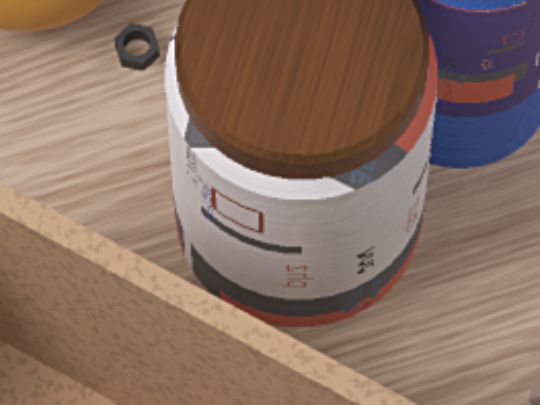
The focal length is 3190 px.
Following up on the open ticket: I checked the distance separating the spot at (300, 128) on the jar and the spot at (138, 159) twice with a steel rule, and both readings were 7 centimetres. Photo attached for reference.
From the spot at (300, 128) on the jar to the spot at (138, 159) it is 7 centimetres.
